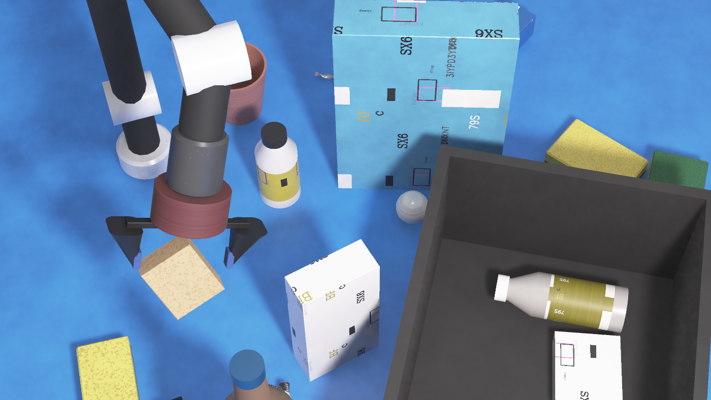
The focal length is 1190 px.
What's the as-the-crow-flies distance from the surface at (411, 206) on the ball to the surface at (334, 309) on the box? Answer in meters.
0.23

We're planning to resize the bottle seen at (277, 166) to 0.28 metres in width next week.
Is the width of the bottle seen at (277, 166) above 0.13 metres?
no

